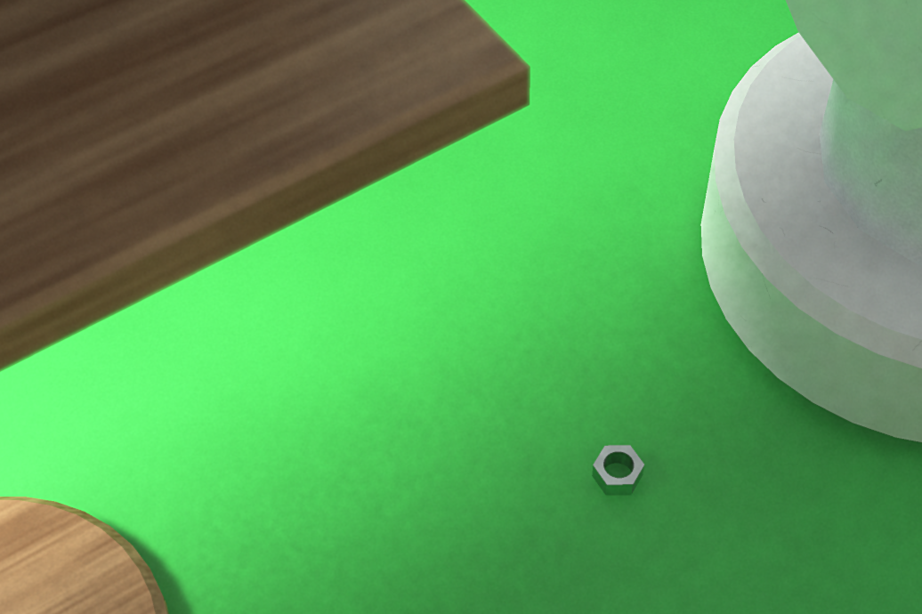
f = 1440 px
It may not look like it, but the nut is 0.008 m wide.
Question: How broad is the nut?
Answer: 0.008 m wide.

